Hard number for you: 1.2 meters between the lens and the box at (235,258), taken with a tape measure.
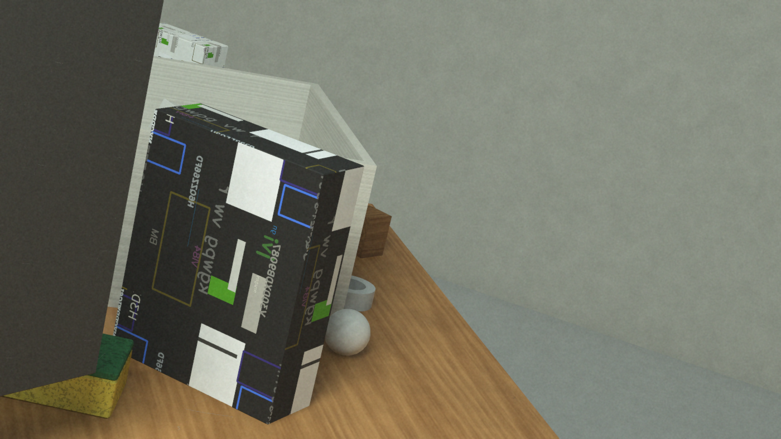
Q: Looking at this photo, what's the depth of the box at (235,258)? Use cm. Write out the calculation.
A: Depth = 120.0 cm (given)
No estimate is needed, so the answer is 120.0 cm.
